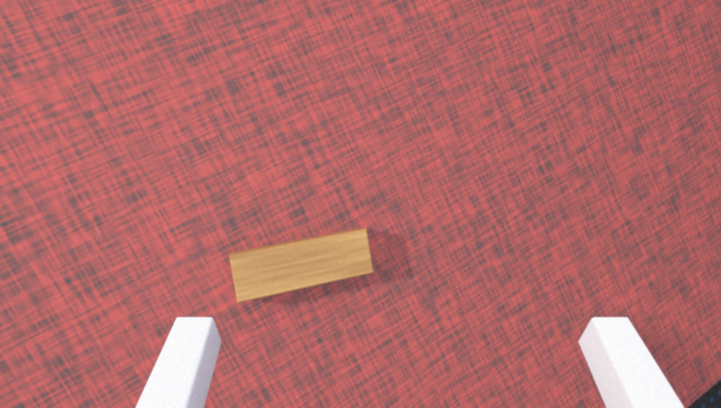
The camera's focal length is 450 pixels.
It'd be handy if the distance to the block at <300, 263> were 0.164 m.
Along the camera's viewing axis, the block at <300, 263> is 0.212 m out.
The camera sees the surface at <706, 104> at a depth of 0.301 m.
